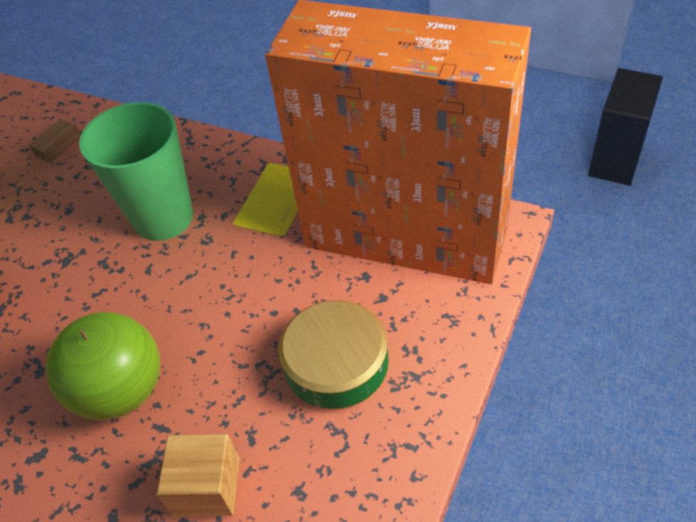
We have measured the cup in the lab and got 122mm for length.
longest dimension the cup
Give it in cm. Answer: 12.2 cm
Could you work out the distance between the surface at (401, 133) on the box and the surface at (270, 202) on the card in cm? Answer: 21.9 cm
